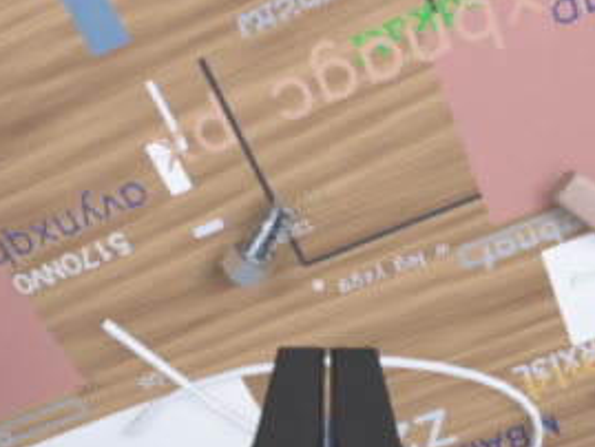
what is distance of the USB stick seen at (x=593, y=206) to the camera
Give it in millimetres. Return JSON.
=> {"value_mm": 300}
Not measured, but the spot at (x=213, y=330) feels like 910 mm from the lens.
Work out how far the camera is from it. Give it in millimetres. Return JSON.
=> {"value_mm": 338}
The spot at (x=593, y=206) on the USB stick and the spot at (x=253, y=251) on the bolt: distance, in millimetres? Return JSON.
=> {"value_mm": 149}
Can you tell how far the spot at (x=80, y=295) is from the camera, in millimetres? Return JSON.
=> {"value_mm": 329}
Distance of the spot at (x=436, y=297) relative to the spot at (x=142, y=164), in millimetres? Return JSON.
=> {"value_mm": 149}
